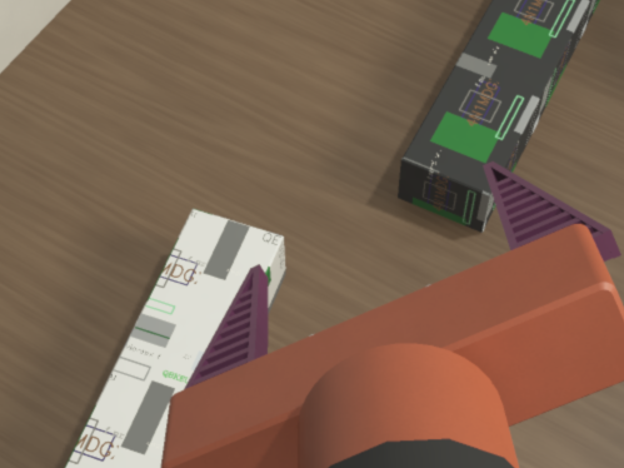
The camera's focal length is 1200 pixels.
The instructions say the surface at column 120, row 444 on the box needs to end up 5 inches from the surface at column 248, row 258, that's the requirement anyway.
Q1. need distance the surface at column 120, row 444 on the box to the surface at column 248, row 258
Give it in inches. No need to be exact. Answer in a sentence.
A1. That's roughly 4 inches.

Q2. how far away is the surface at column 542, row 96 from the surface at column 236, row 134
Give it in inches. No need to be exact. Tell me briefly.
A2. About 6 inches, straight-line.

